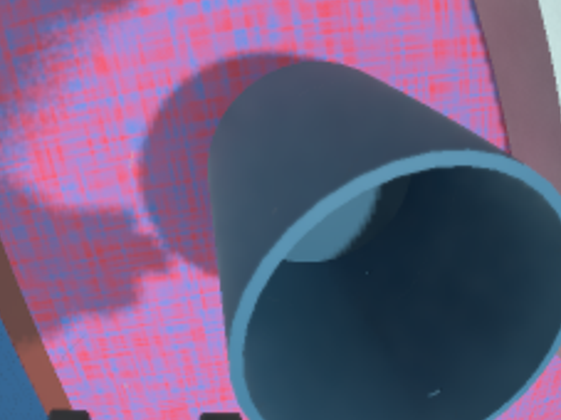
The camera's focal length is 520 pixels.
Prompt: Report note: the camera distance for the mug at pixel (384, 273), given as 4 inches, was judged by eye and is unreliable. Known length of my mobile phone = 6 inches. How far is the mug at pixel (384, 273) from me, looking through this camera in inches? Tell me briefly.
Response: Depth: 8 inches.

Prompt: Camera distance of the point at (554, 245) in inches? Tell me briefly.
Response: 5 inches, roughly.

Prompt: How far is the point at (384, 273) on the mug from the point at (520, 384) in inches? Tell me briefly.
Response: The distance is about 3 inches.

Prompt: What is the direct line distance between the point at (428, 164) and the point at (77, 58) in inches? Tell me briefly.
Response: approx 5 inches

